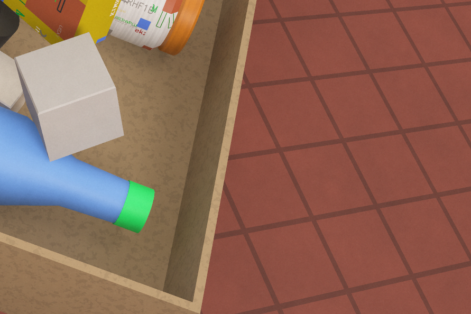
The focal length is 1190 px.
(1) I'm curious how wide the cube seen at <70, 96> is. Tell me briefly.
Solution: Measured across, the cube seen at <70, 96> comes to 5.5 cm.
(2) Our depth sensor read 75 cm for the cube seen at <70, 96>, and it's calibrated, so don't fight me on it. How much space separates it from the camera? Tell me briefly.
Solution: The distance from the camera to the cube seen at <70, 96> is 75 cm.
